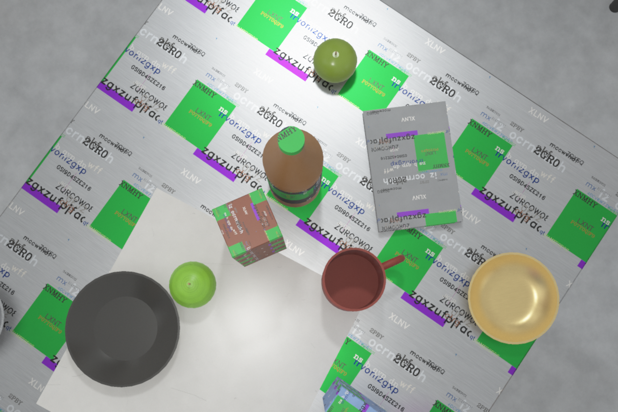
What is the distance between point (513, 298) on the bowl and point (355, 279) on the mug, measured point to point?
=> 227 mm
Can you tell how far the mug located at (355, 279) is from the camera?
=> Maybe 1210 mm.
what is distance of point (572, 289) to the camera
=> Somewhere near 2016 mm.
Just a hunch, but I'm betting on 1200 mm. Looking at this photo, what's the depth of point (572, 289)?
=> Looks like 2016 mm.
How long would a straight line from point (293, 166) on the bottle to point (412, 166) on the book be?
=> The distance is about 275 mm.
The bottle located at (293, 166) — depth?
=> I'd estimate 1000 mm.
